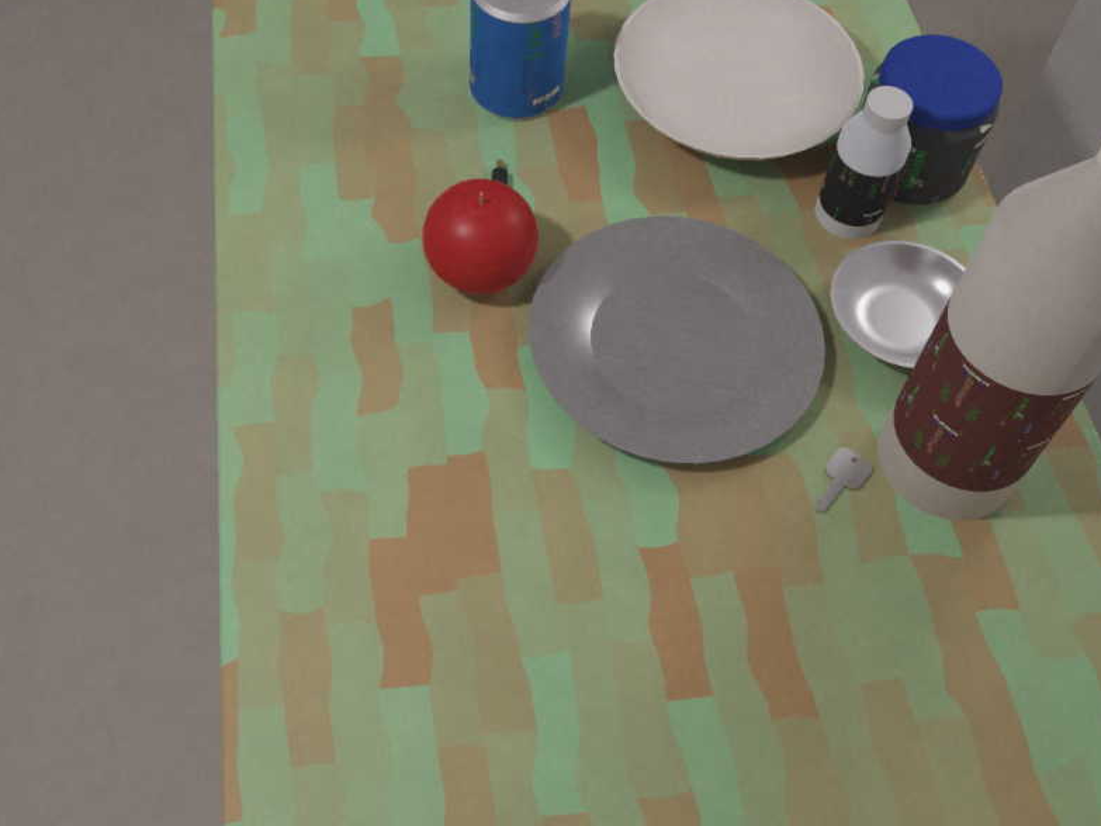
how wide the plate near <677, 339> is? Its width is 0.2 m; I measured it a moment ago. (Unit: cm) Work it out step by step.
Actual size ≈ 20.0 cm (your figure)
Answer: 20.0 cm
